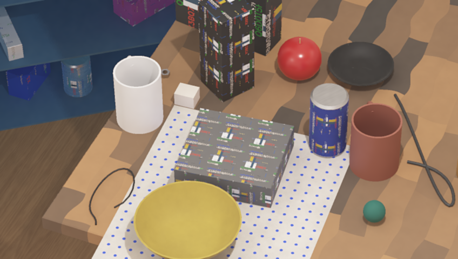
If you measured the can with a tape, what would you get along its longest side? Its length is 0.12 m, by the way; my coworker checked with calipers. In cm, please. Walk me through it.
Actual span = 12.0 cm, as given
No estimate is needed, so the answer is 12.0 cm.
